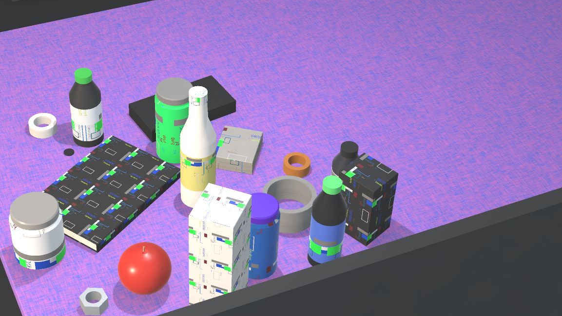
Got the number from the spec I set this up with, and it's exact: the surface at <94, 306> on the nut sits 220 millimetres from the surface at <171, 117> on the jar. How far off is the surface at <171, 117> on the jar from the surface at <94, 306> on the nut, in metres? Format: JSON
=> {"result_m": 0.22}
